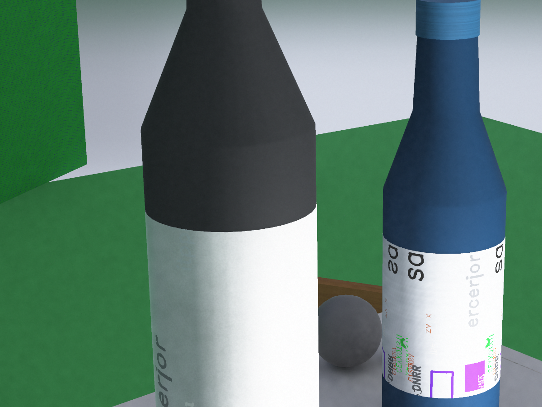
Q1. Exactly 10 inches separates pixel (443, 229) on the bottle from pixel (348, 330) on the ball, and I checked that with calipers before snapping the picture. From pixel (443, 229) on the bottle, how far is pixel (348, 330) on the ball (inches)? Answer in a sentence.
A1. The straight-line distance between pixel (443, 229) on the bottle and pixel (348, 330) on the ball is 10 inches.

